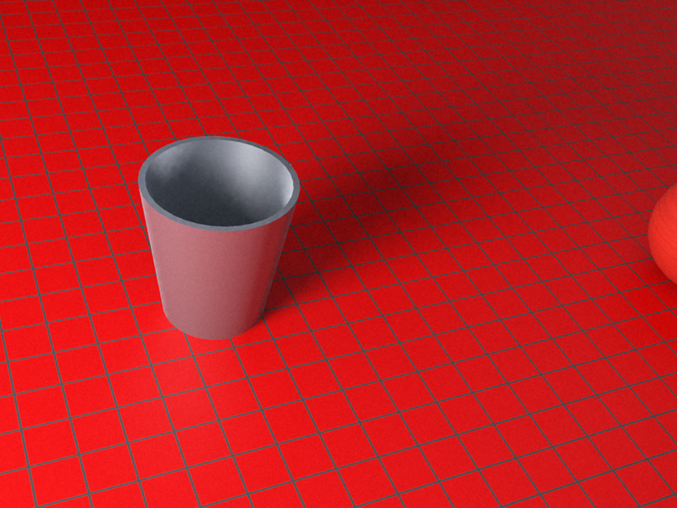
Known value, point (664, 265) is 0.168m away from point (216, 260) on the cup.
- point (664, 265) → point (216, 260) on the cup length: 0.168m
